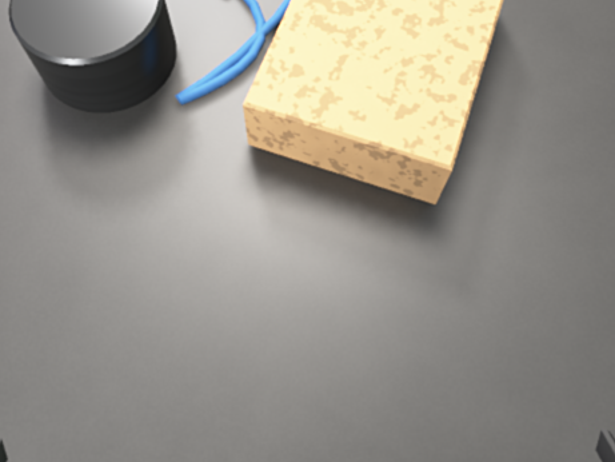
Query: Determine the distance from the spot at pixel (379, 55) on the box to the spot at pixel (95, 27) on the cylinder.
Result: 75 millimetres
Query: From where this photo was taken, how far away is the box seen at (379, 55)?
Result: 167 millimetres
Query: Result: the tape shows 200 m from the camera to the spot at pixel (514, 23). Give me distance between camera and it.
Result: 200 m can't be right. It looks like about 199 millimetres.
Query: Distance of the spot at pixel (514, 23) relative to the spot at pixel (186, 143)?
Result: 108 millimetres
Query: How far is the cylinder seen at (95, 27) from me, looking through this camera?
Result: 165 millimetres
